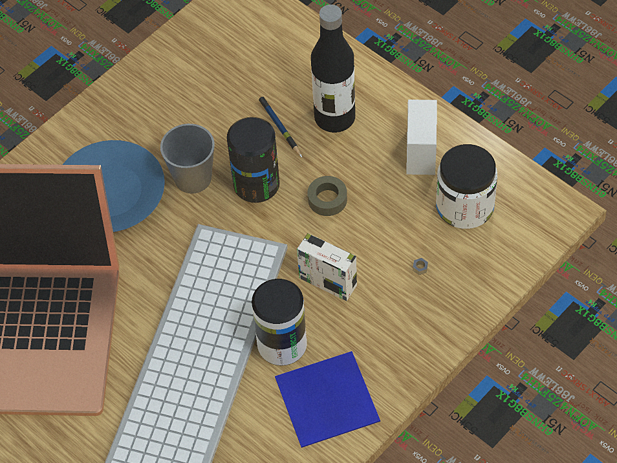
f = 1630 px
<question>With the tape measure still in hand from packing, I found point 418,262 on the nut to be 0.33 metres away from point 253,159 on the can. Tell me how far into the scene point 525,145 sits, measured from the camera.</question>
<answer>4.1 metres</answer>
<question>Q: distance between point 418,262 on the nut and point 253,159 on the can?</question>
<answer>0.33 metres</answer>
